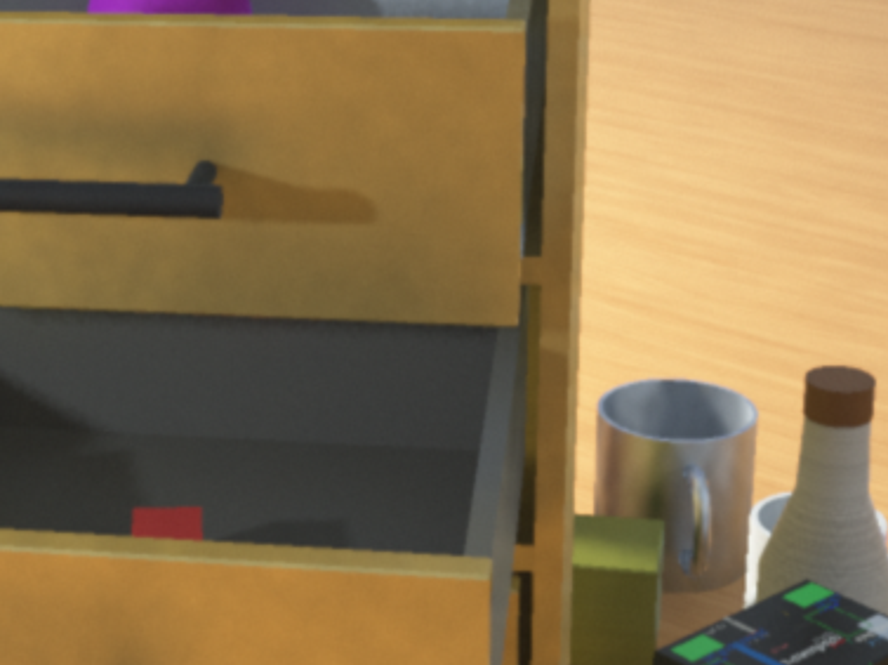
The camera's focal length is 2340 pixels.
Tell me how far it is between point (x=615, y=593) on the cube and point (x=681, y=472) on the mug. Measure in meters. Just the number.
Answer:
0.1
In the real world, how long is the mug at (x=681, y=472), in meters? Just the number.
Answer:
0.13
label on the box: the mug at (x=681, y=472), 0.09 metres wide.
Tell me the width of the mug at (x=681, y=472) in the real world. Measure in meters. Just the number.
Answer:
0.09
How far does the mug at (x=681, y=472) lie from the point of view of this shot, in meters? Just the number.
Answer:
1.34
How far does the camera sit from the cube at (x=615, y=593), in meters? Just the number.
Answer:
1.27
